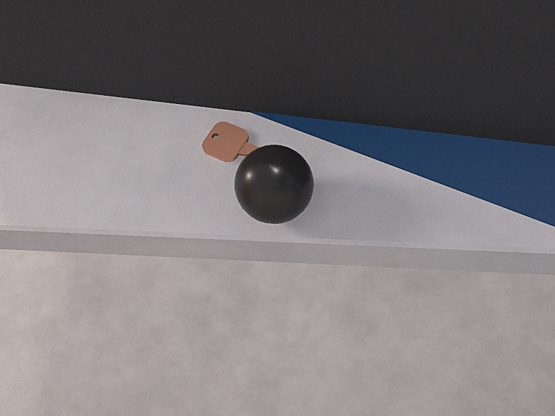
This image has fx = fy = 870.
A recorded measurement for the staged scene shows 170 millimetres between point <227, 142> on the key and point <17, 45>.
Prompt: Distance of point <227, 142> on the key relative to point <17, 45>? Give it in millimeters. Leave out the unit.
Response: 170

